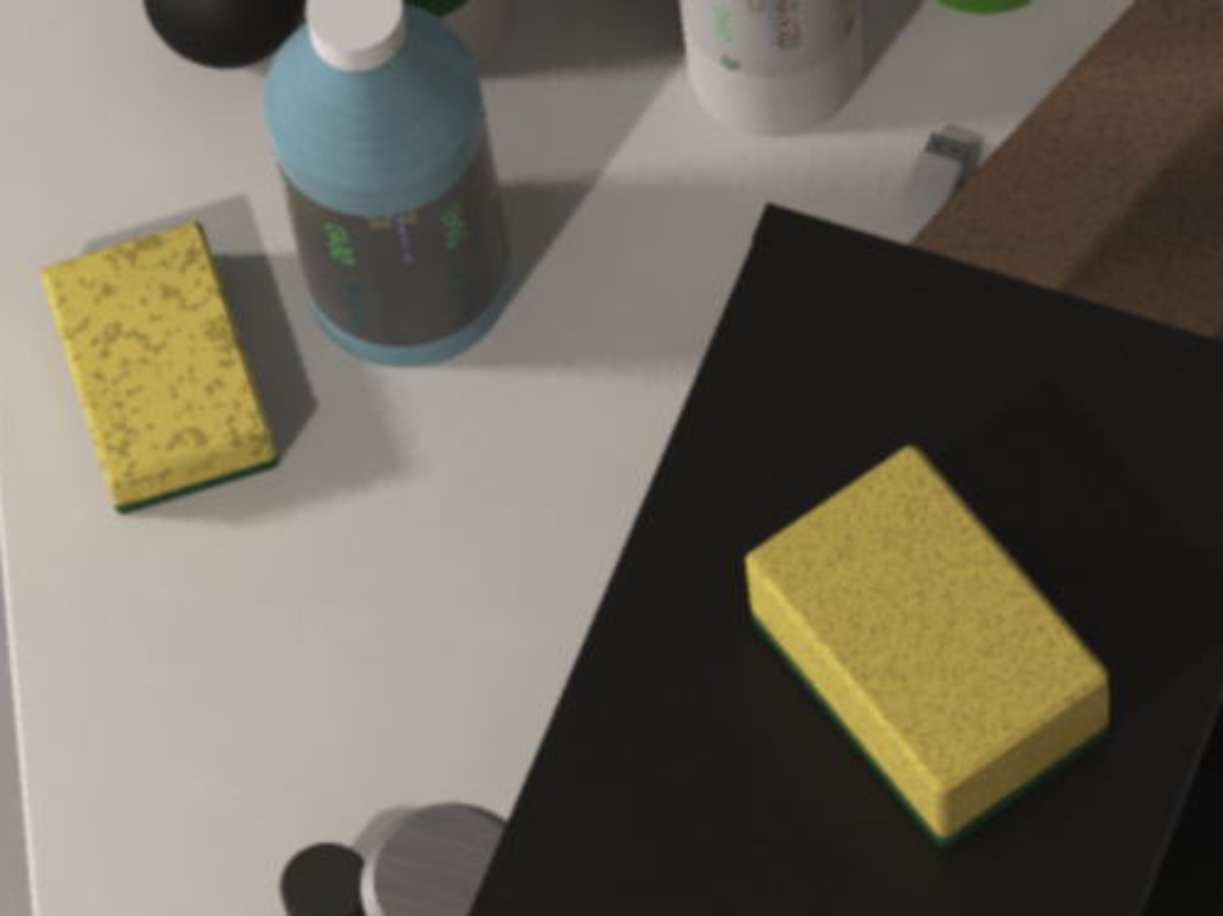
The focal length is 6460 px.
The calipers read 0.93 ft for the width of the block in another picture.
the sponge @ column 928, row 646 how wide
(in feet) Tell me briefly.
I'd estimate 0.2 ft.

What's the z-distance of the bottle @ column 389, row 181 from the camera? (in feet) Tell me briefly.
I'd estimate 6.8 ft.

